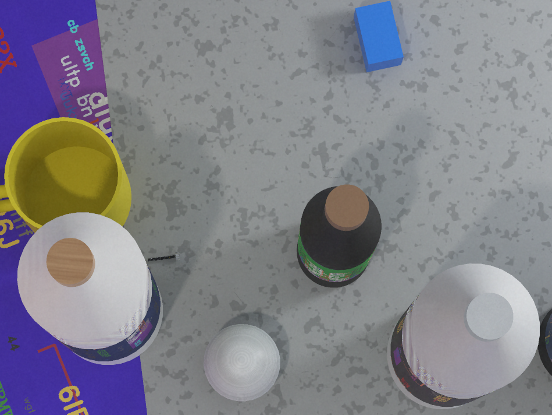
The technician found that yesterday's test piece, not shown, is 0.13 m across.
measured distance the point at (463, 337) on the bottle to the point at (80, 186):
0.42 m
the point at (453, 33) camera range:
1.51 m
